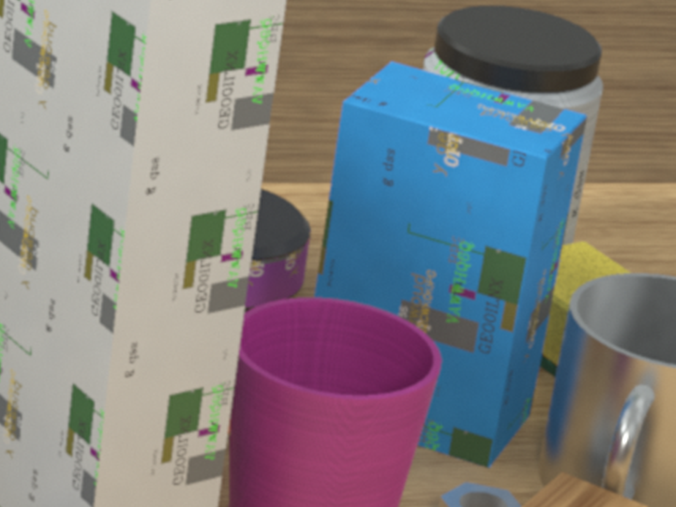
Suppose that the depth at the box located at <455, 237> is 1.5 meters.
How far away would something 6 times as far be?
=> 9 meters
